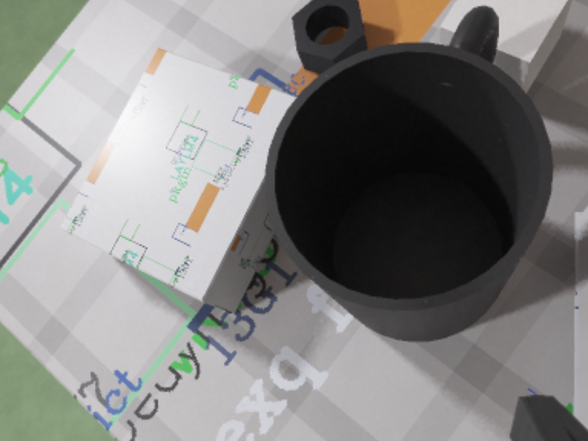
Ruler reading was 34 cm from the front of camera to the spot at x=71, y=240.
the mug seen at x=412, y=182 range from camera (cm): 29.6
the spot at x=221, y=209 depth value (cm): 27.3
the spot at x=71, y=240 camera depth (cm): 34
